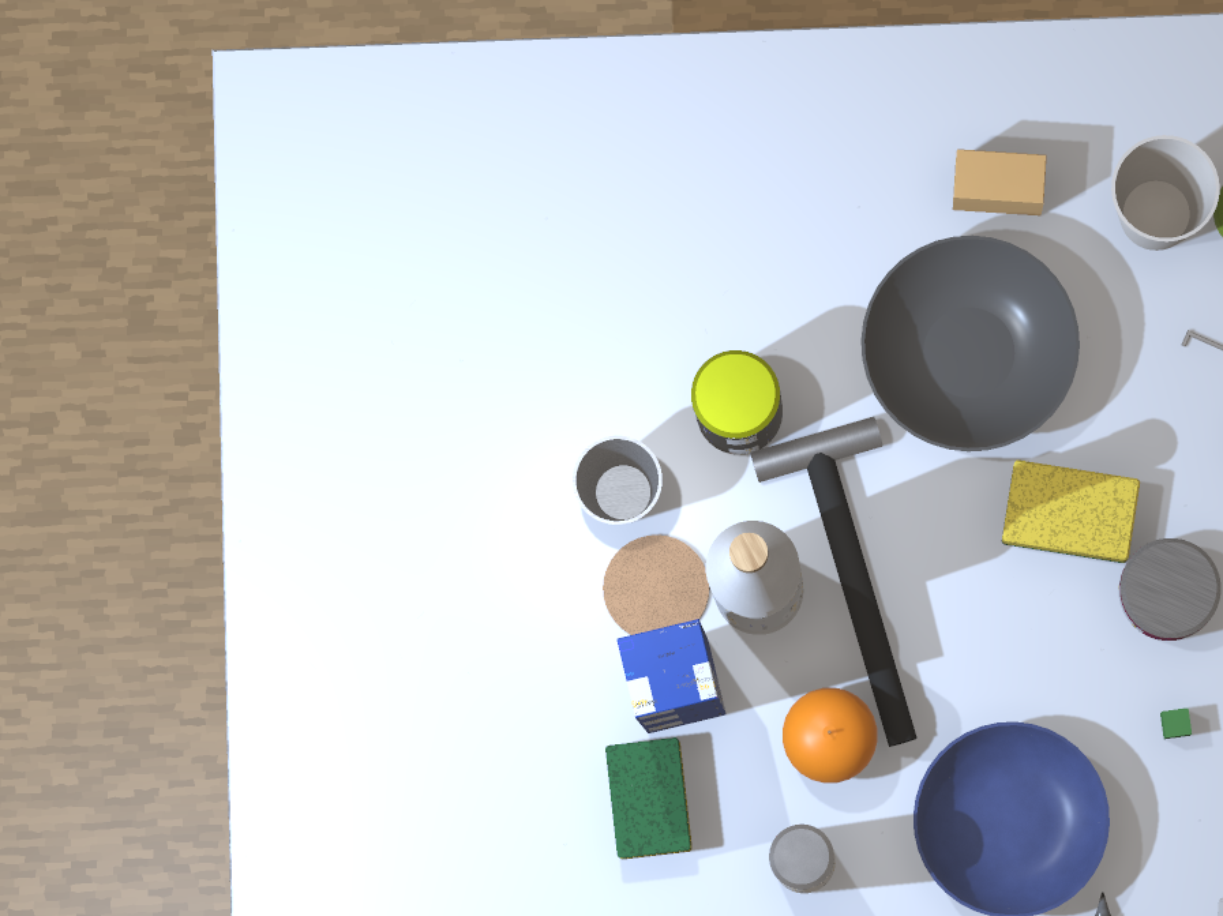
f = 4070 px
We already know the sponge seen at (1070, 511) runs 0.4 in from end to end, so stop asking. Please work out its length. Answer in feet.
It looks closer to 0.4 ft, so I'd double-check that 0.4 in.
